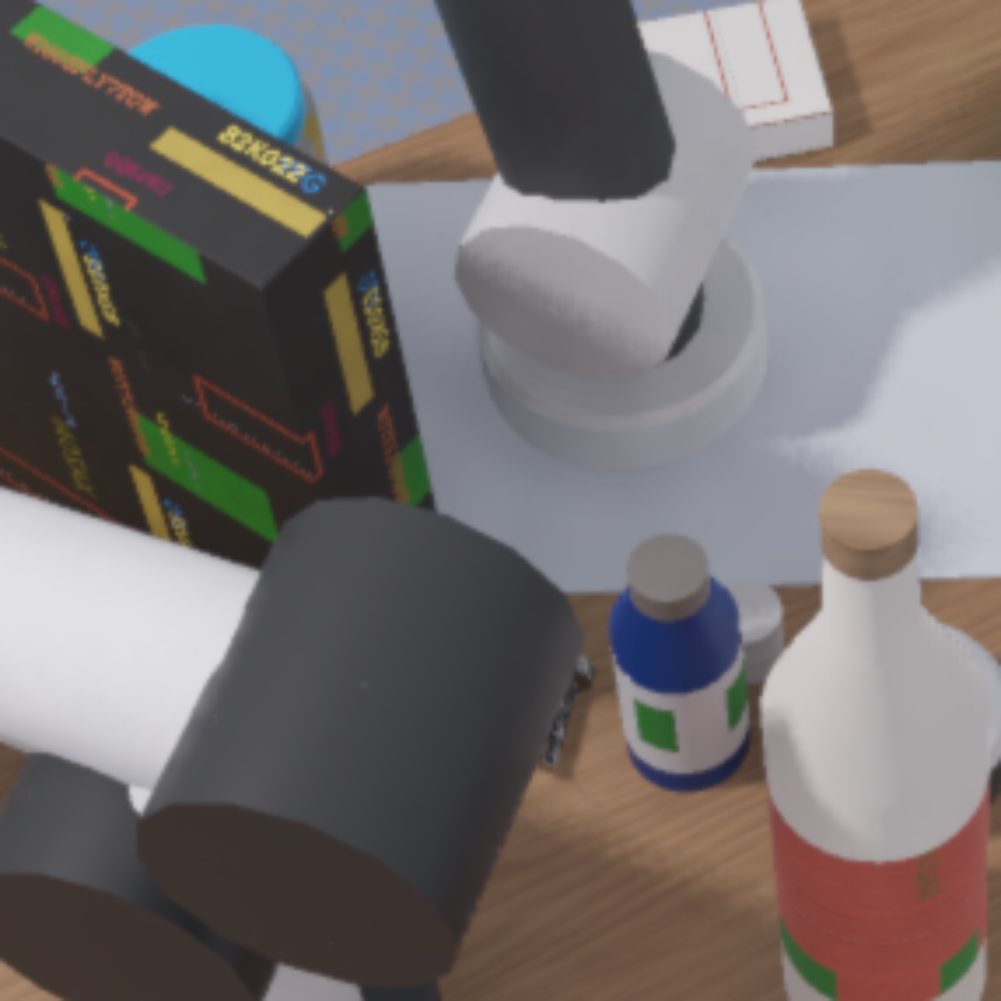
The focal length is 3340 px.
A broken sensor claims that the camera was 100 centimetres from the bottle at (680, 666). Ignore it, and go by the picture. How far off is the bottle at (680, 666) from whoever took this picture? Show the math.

Physical size ≈ 4.5 cm
Endpoints: (618, 671), (740, 654)
Size in pixels = √((740 − 618)² + (671 − 654)²) = 123 px
Distance from the camera = focal length × physical size ÷ size in pixels = 3340 × 4.5 ÷ 123 = 122.2 cm
